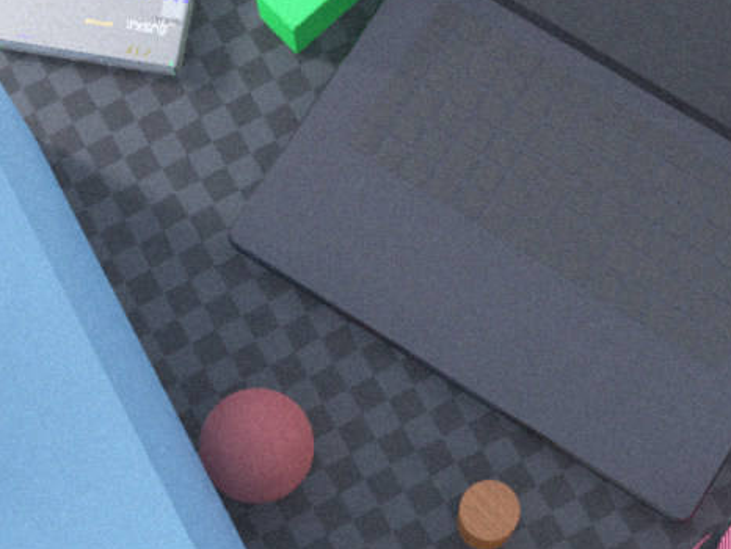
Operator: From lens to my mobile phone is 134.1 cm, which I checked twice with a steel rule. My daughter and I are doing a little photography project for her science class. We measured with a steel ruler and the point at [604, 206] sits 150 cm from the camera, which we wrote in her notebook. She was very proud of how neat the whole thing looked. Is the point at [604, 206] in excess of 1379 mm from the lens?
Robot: yes
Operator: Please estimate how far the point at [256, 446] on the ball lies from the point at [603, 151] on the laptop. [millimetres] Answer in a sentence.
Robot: I get 335 mm.
